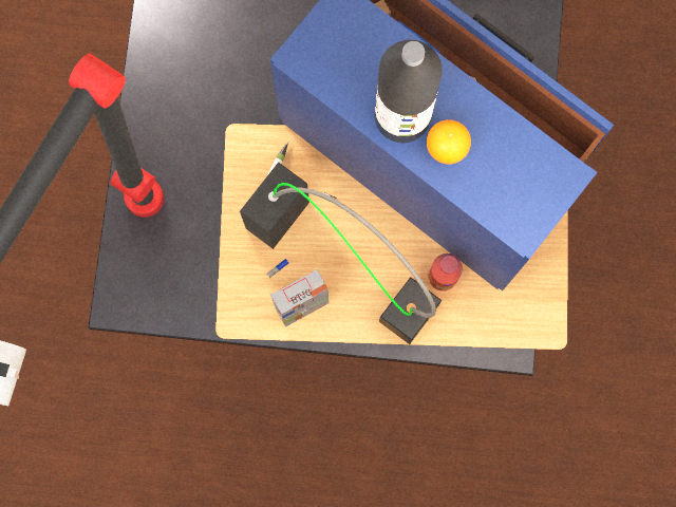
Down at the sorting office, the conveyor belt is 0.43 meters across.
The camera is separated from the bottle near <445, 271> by 2.25 meters.
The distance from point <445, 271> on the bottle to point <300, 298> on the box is 0.25 meters.
